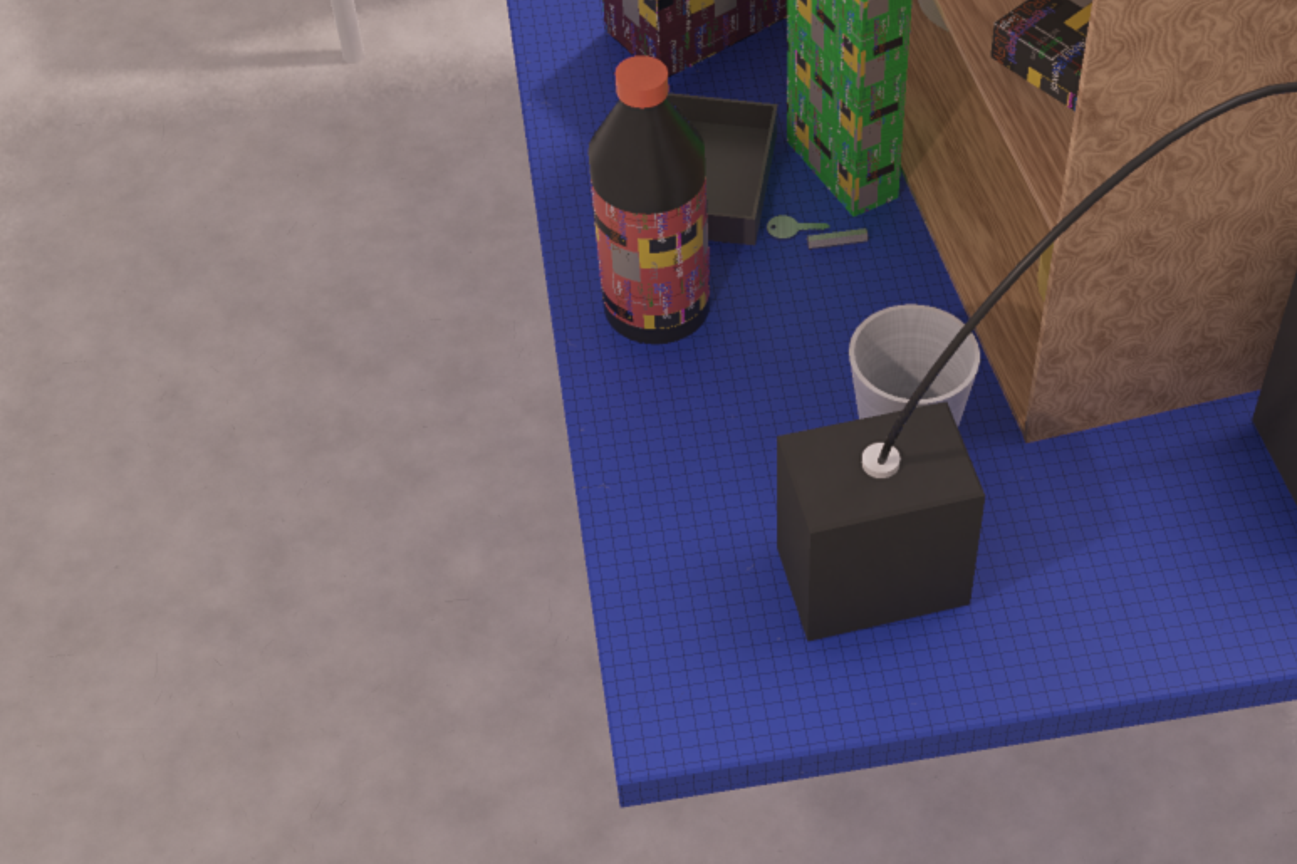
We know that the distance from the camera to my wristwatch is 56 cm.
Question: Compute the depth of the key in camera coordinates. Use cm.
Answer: ~136.1 cm

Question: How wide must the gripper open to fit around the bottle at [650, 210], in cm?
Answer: ~6.7 cm

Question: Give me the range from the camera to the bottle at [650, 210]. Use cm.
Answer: ~119.9 cm

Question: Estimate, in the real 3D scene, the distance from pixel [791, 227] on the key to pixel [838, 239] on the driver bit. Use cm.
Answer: ~3.5 cm

